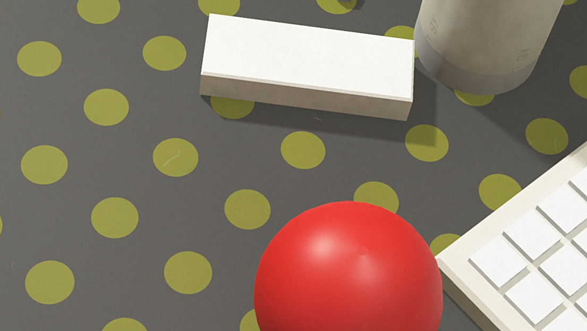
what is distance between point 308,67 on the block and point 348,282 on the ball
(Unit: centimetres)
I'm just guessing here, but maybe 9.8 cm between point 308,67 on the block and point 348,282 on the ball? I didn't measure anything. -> 13.2
